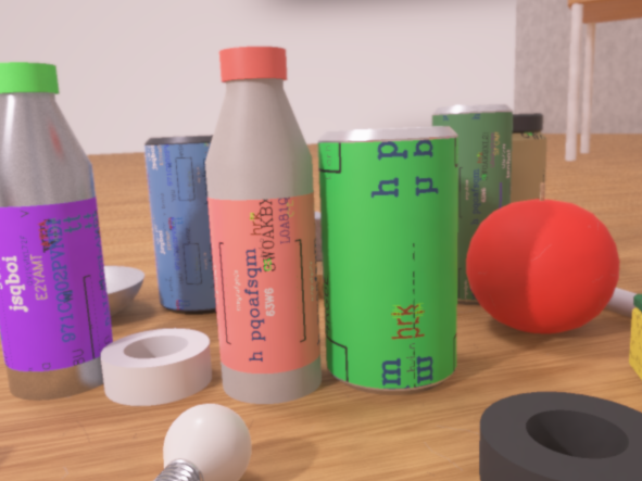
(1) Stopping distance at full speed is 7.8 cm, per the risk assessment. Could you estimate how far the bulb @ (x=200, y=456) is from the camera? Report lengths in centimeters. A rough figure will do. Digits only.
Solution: 19
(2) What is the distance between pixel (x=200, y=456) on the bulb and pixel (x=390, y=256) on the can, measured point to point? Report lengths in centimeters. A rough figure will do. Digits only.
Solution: 12
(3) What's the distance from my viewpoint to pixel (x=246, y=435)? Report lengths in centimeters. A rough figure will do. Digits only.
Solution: 20
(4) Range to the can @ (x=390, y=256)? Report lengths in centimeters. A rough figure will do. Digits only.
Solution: 26
